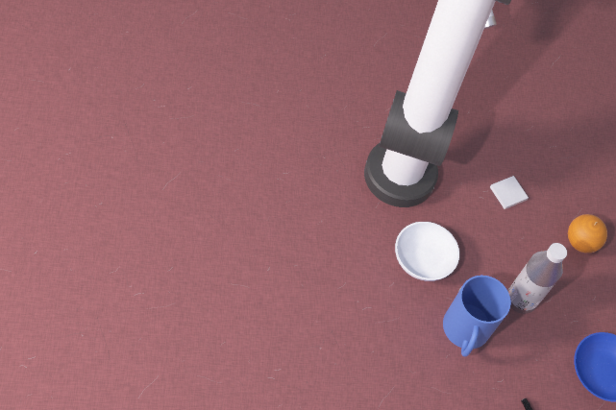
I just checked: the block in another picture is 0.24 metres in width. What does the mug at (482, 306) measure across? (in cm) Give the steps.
Depth ≈ 151.7 cm
Edge pixels: (454, 299), (495, 329)
Size in the image = sqrt((495 - 454)^2 + (329 - 299)^2) = 51 px
Focal length ≈ 940 px
Physical size = depth * size in the image / focal length = 151.7 * 51 / 940 = 8.2 cm
